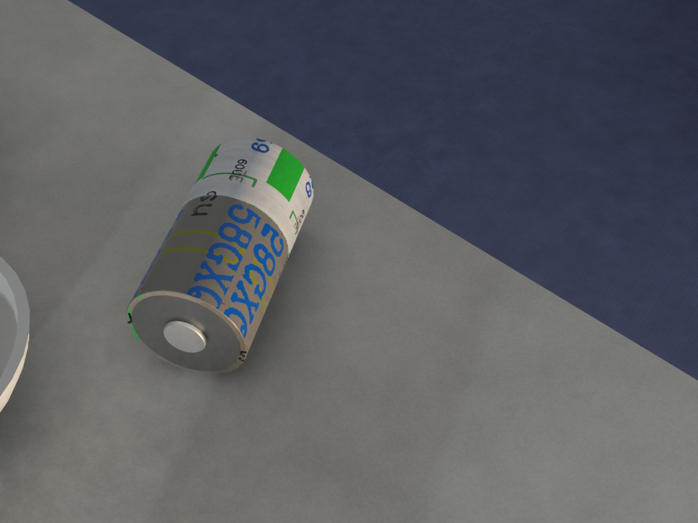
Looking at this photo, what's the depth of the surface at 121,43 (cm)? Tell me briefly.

Maybe 38 centimeters.

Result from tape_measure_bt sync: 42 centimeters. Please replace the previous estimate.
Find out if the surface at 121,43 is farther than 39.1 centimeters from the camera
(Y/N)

Y

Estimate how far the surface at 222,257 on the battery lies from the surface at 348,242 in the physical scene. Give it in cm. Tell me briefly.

It comes to 6.3 centimeters.

